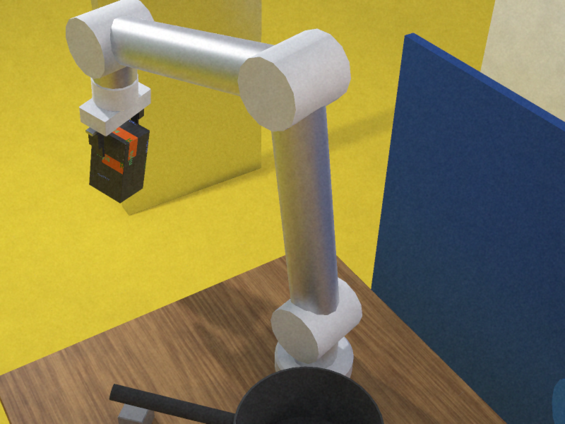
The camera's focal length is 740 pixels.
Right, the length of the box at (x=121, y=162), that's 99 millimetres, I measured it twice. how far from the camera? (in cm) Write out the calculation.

Real span ≈ 9.9 cm (from the question)
Edge pixels: (113, 198), (122, 124)
Span in the image = √((122 − 113)² + (198 − 124)²) = 75 px
Depth = focal length × real span ÷ span in the image = 740 × 9.9 ÷ 75 = 97.7 cm
